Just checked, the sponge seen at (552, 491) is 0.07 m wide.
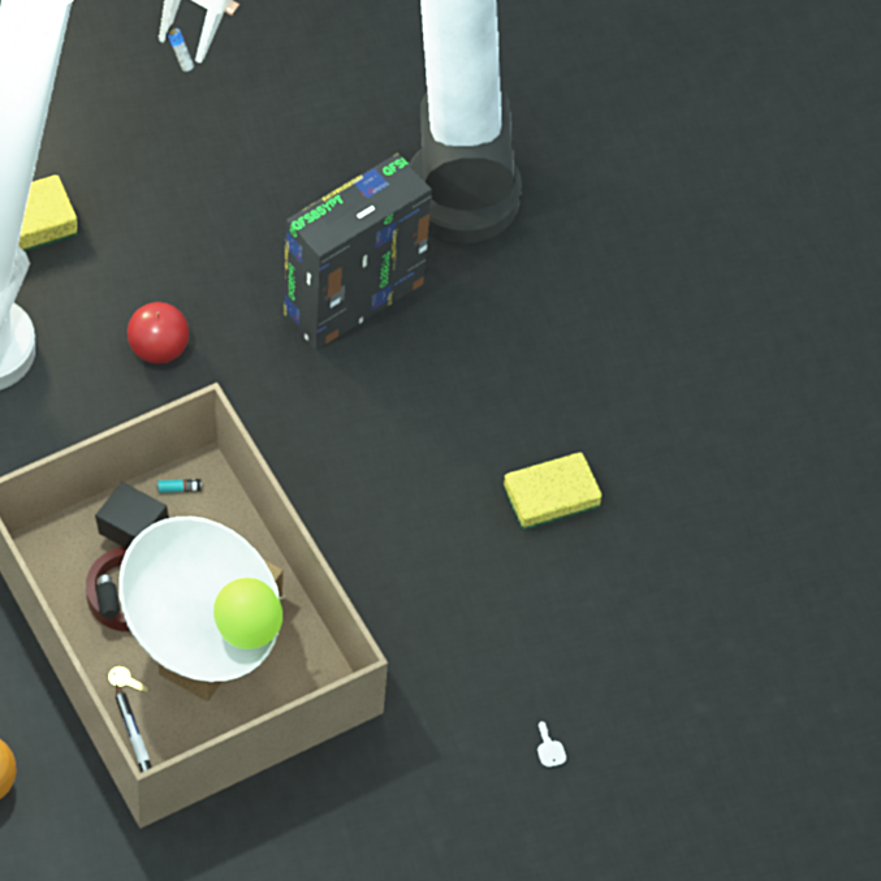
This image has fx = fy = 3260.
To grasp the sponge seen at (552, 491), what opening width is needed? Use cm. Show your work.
Real size = 7.0 cm (as stated)
No estimate is needed, so the answer is 7.0 cm.
